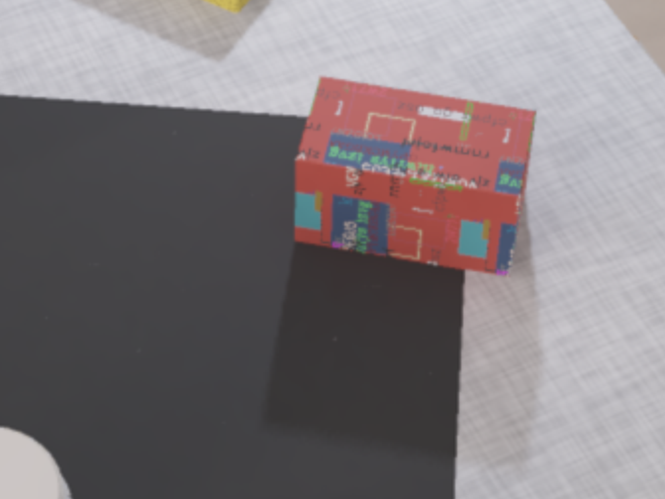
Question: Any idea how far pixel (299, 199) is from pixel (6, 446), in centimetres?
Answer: 25.1

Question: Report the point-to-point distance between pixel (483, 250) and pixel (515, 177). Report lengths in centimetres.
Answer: 5.2

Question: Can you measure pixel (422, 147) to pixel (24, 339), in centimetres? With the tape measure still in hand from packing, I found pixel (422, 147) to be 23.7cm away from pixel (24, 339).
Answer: 23.7

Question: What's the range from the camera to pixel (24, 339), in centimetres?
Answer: 120.1

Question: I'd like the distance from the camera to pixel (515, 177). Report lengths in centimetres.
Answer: 118.9

